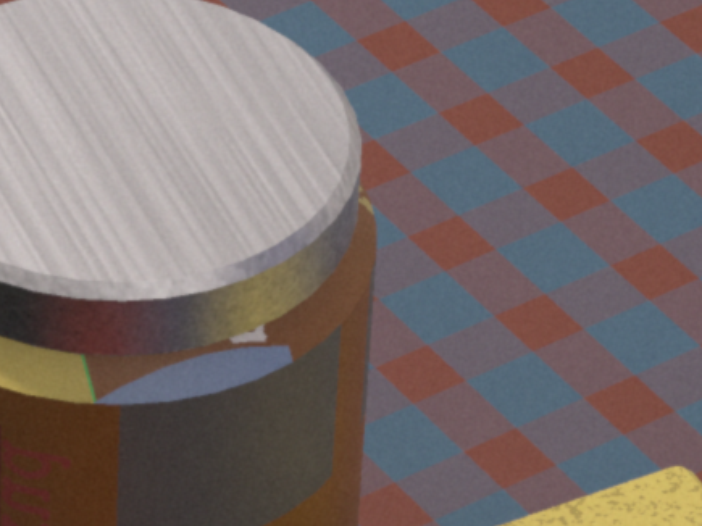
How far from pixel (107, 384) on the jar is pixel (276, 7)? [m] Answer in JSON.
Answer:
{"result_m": 0.244}
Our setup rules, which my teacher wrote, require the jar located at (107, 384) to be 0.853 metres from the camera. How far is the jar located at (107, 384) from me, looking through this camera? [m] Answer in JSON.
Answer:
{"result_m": 0.843}
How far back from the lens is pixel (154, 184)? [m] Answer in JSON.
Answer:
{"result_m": 0.852}
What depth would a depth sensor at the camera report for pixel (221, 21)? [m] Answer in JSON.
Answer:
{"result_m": 0.885}
